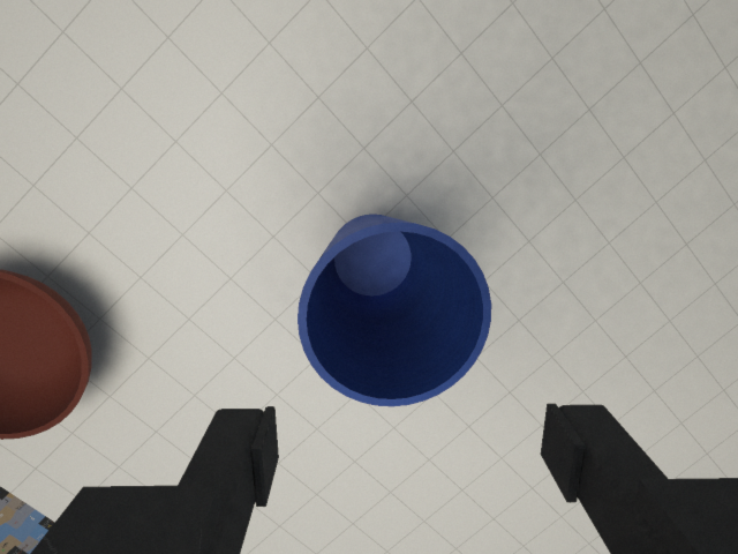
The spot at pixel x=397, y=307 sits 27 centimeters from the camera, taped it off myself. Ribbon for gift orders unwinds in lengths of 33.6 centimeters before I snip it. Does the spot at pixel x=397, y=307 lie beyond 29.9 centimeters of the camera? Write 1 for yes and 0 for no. 0
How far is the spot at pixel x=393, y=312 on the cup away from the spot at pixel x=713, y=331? The vector from the spot at pixel x=393, y=312 on the cup to the spot at pixel x=713, y=331 has a length of 23.7 centimeters.
